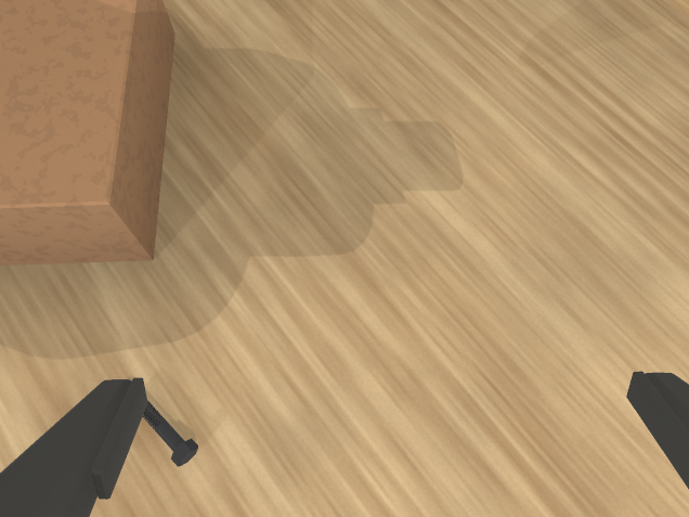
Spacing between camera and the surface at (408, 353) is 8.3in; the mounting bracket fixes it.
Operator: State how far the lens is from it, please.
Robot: 8.3in
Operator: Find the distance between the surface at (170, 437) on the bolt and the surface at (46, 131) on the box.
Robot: approximately 4.2in
